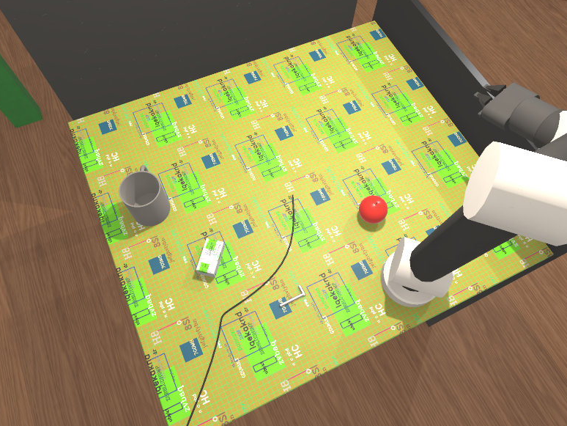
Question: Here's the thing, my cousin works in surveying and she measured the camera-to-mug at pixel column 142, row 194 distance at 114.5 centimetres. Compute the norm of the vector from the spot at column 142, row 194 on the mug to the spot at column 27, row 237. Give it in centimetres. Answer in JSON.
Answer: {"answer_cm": 132.4}

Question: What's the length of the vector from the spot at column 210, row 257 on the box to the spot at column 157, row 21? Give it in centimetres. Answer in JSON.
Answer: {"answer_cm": 71.8}

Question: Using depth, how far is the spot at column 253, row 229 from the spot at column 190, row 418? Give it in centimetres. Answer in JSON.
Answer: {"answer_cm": 45.8}

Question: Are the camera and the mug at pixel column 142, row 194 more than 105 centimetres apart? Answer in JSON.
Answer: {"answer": true}

